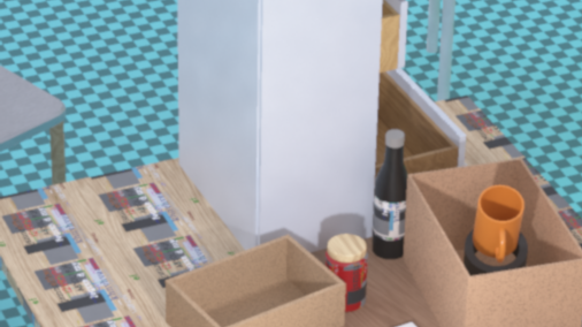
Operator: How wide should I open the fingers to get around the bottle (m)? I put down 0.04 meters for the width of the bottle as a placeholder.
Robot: 0.05 meters
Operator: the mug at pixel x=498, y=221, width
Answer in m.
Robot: 0.07 meters
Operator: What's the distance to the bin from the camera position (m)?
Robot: 3.85 meters
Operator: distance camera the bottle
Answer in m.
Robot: 3.91 meters
